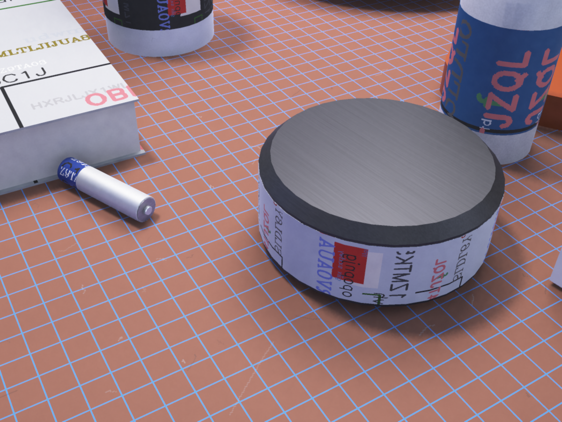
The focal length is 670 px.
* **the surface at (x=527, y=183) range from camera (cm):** 27.9
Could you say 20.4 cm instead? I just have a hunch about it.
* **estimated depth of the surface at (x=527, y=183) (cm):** 27.9
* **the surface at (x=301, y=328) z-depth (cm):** 21.6
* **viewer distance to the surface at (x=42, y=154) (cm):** 26.7
